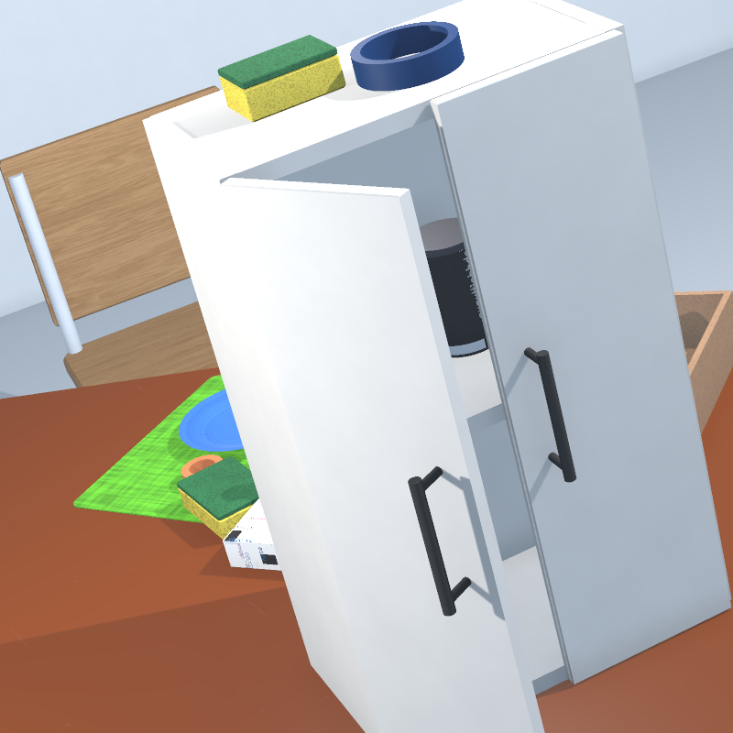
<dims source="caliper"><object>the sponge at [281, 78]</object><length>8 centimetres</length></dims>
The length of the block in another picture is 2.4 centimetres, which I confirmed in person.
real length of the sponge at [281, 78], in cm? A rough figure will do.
8
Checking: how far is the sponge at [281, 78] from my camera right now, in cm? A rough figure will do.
133
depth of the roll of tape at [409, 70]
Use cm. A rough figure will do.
132
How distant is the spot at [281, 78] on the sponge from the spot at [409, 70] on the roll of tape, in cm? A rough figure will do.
8
